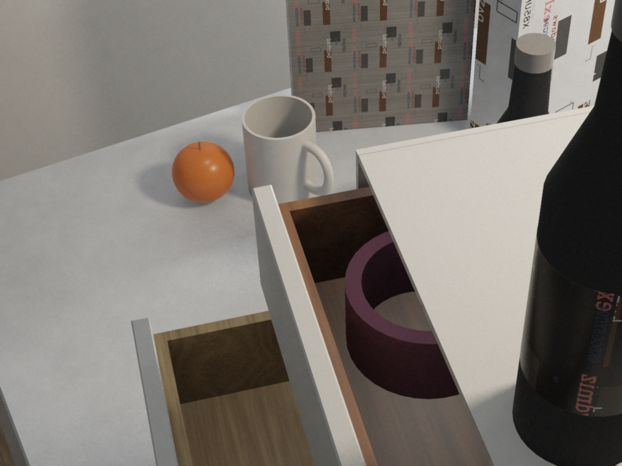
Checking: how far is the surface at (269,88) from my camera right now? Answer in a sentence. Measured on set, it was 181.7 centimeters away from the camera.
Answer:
The camera sees the surface at (269,88) at a depth of 181.7 centimeters.
